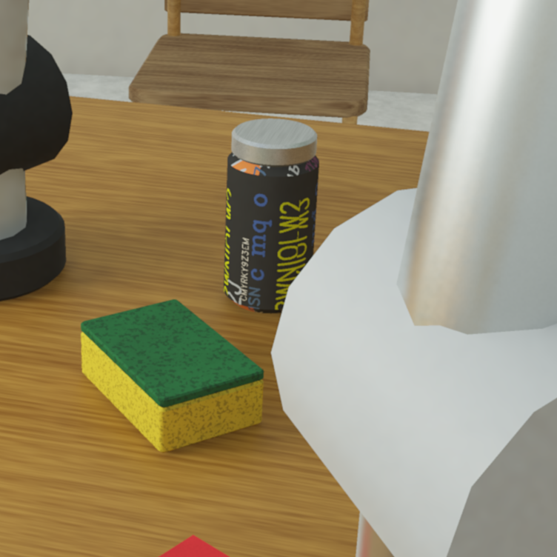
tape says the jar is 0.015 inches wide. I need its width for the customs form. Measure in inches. Roughly 2.3 inches. The 0.015 inches figure must have the wrong number or unit.
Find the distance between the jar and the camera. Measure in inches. 32.2 inches
